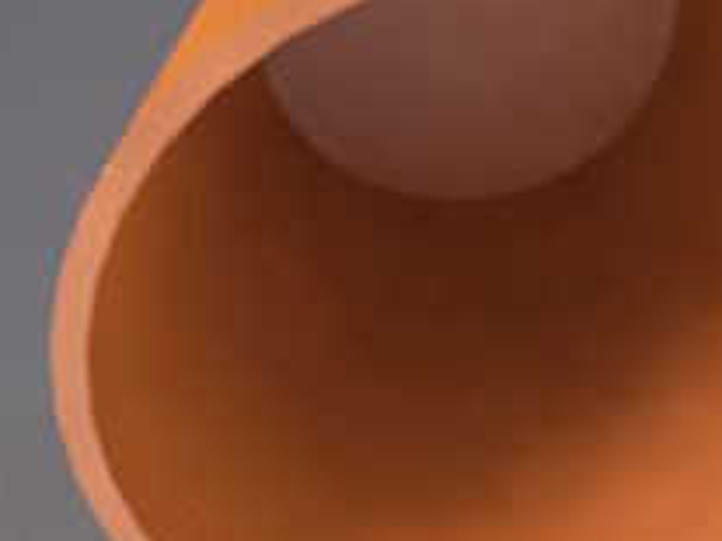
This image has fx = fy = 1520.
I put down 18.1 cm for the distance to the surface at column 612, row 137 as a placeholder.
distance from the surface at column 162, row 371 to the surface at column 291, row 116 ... 6.3 cm
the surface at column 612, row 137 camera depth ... 21.6 cm
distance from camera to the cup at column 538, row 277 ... 20.8 cm
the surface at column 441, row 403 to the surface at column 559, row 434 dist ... 1.5 cm
